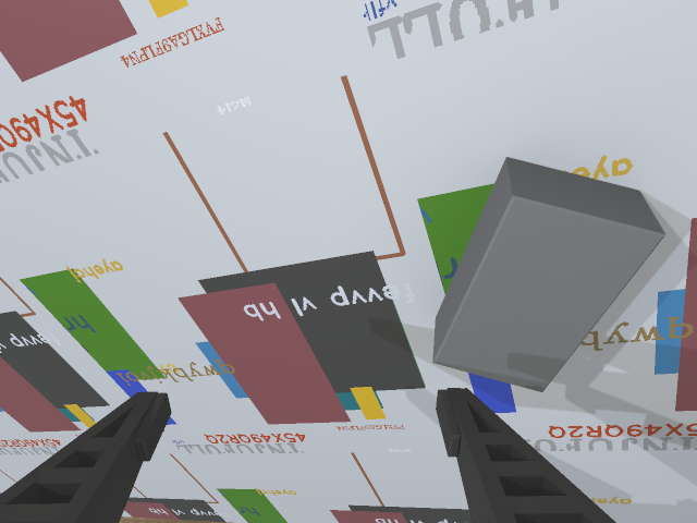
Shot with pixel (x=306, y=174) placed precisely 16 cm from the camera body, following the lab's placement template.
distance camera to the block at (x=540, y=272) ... 13.6 cm
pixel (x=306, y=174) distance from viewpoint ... 16 cm
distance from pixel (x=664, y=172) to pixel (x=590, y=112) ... 3 cm
